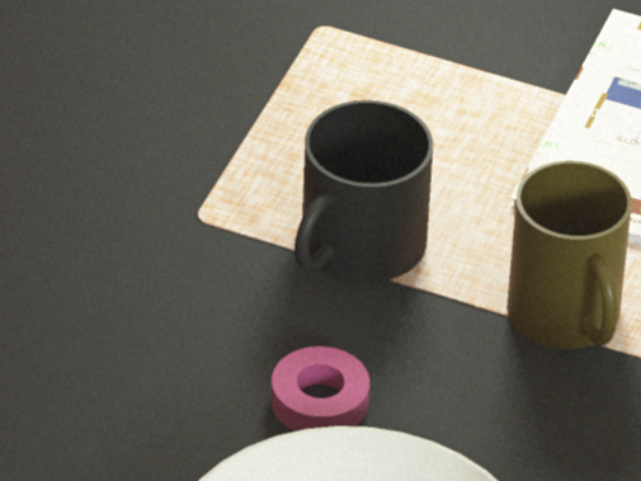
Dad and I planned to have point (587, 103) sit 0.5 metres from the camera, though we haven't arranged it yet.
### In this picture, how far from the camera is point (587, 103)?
Close to 3 metres.

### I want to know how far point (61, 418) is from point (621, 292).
I'd say 0.4 metres.

